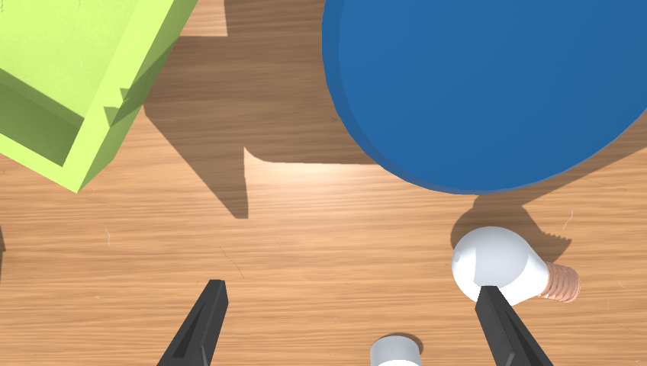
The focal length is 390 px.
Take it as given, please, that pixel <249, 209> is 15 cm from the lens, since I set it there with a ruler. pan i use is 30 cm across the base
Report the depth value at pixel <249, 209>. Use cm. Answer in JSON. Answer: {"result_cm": 15}
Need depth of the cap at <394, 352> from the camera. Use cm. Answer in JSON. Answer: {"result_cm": 18}
